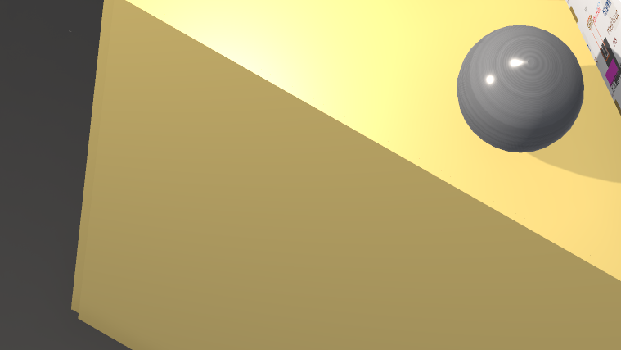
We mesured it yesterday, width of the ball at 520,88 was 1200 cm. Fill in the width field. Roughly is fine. Roughly 7 cm. The 1200 cm figure must have the wrong number or unit.
